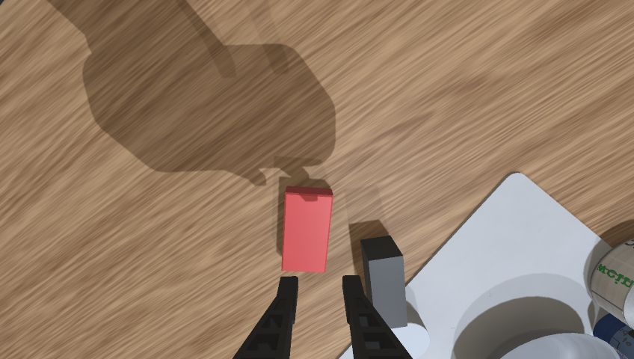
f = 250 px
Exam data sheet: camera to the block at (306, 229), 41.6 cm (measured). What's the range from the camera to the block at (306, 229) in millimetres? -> 416 mm.
